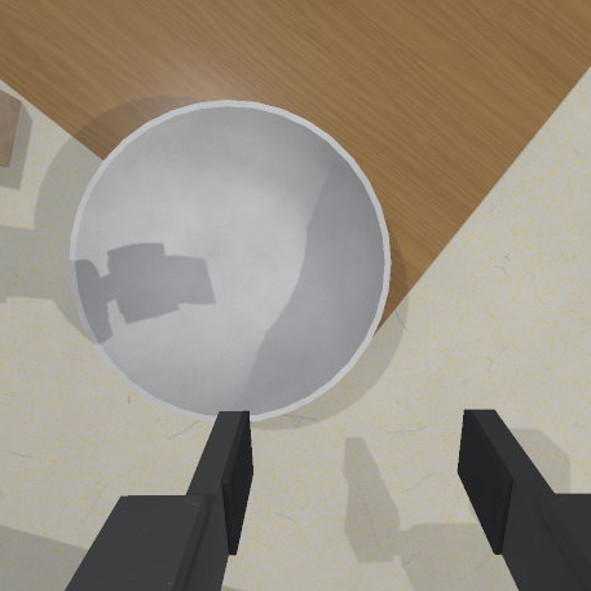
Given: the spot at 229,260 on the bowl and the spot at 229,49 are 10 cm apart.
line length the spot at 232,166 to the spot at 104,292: 8 cm
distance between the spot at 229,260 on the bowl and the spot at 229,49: 10 cm
